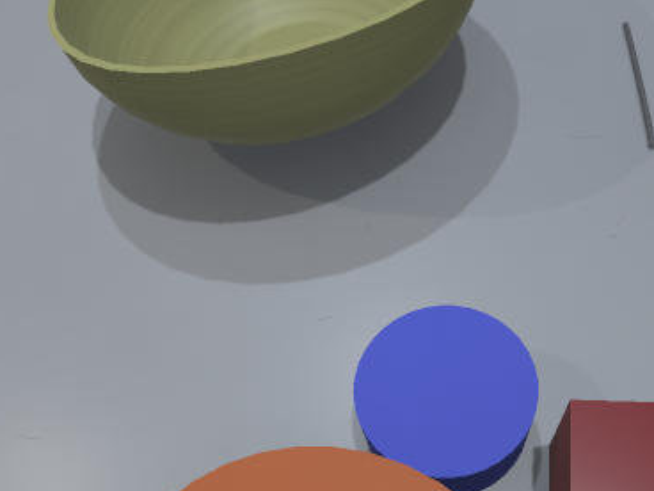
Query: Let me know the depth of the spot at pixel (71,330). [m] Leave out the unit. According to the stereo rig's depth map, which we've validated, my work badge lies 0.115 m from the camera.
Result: 0.244
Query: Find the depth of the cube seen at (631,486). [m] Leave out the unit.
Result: 0.139
